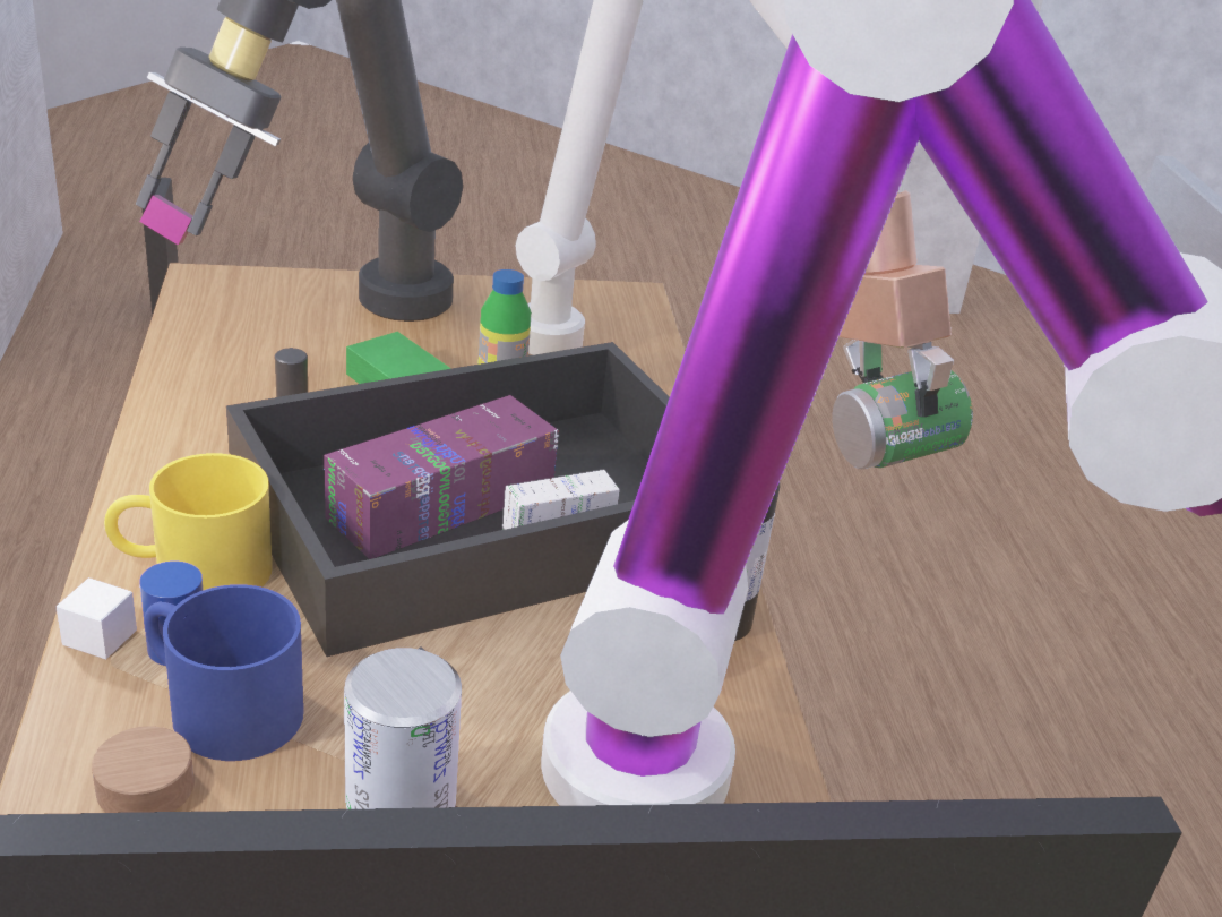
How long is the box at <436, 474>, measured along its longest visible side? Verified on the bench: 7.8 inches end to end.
7.8 inches
